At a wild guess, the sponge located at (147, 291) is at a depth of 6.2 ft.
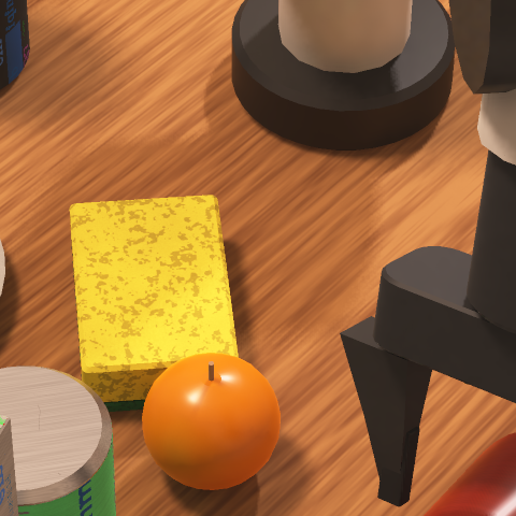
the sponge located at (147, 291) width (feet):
0.2
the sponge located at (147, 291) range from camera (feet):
4.1
